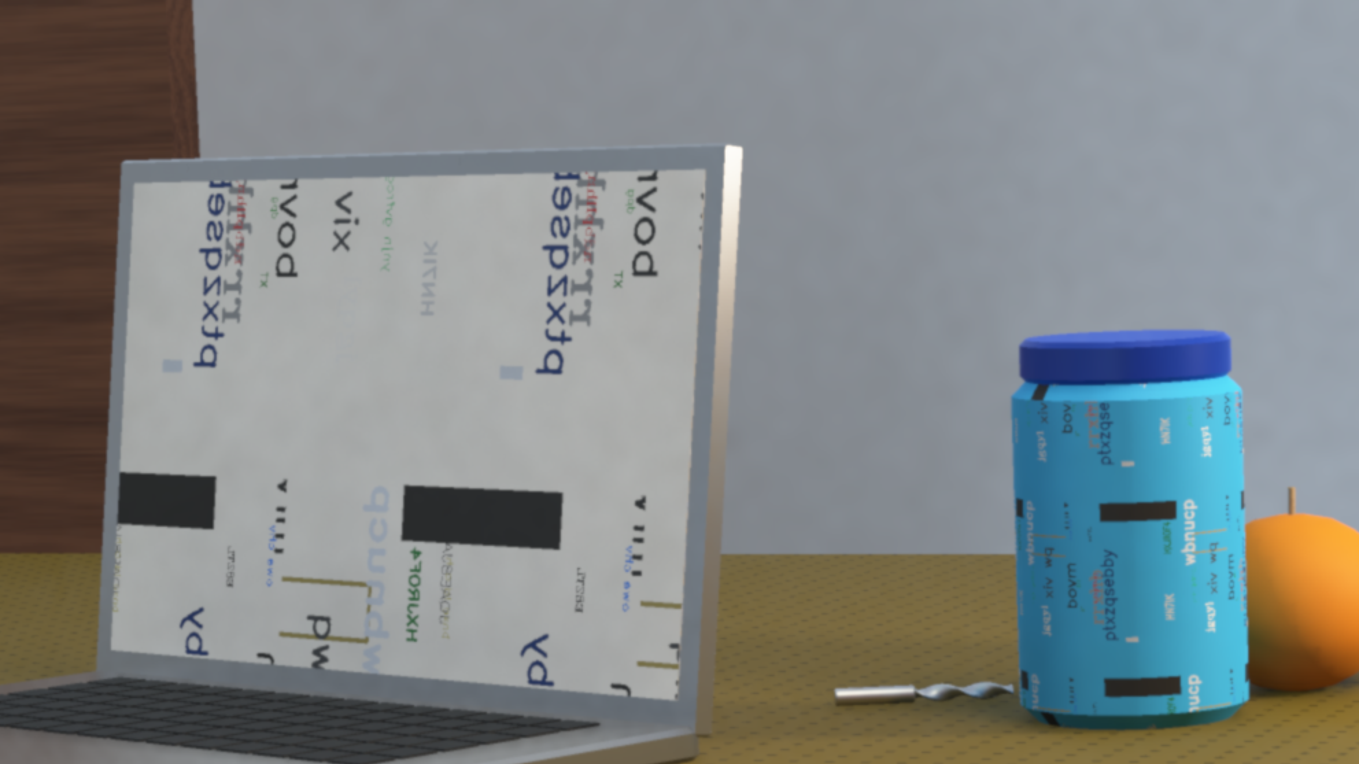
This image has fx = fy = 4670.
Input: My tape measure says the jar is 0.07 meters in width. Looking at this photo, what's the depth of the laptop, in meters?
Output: ~1.5 meters
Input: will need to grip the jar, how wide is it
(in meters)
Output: 0.07 meters
